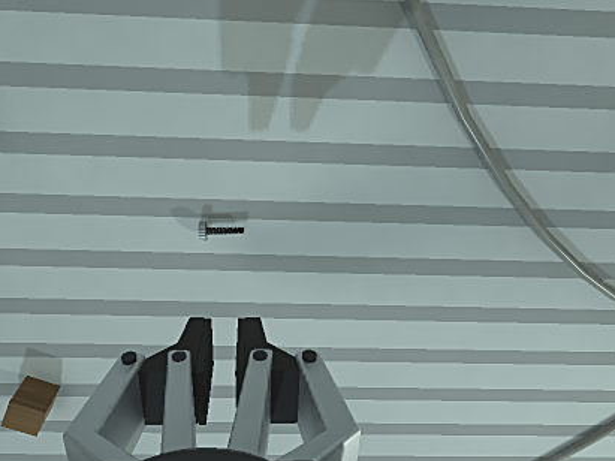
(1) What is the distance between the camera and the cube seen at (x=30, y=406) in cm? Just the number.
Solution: 21.4
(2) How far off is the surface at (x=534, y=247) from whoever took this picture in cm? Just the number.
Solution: 23.4
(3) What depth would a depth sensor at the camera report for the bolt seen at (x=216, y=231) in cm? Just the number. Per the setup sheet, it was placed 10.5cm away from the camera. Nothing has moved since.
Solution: 10.5
